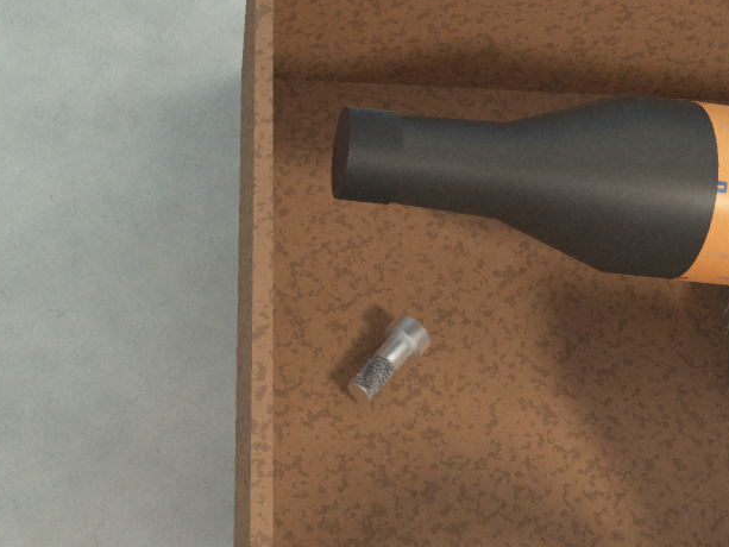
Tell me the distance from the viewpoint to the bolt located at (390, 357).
roughly 48.8 centimetres
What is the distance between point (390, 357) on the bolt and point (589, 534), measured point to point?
roughly 9 centimetres
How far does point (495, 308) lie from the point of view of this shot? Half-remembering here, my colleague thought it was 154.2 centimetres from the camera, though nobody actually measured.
roughly 51.8 centimetres
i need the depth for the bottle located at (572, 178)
roughly 44.3 centimetres
